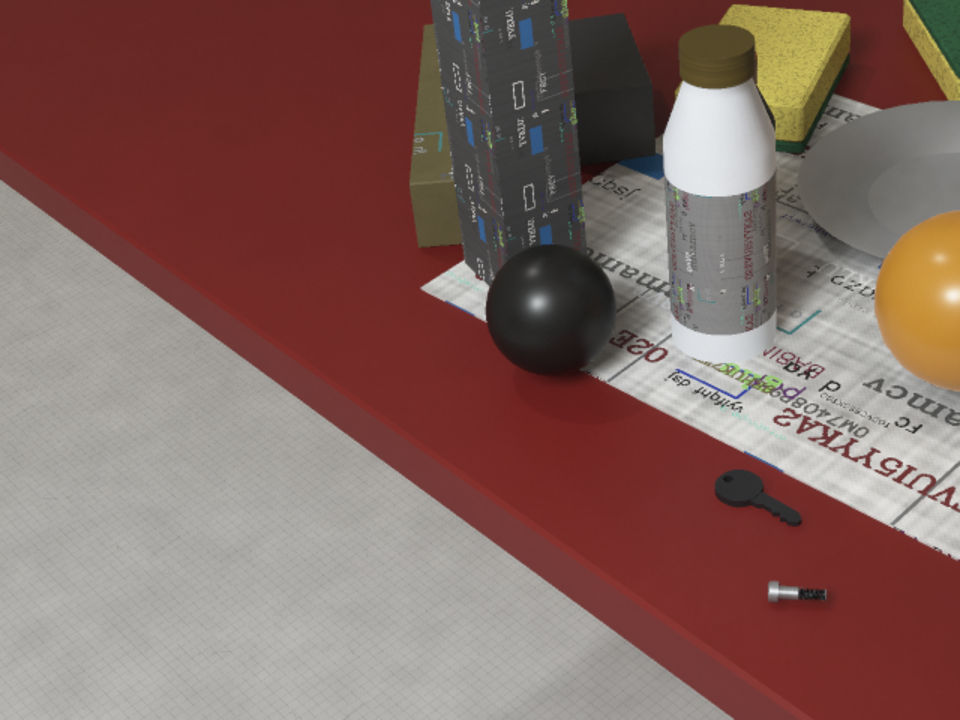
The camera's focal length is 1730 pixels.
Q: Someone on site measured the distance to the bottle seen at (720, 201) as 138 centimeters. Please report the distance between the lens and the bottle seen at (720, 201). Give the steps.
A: Distance ≈ 138.0 cm (as stated)
So the depth is 138.0 cm.
